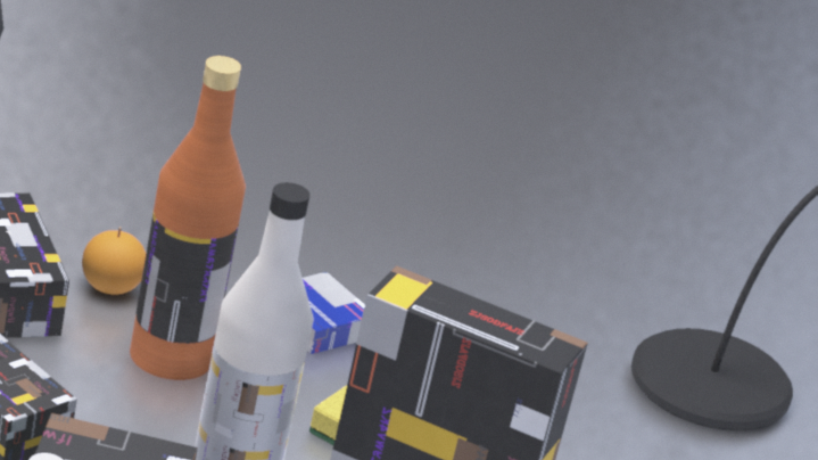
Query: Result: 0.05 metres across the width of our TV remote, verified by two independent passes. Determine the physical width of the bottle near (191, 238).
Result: about 0.07 metres
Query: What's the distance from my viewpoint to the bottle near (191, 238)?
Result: about 2.57 metres
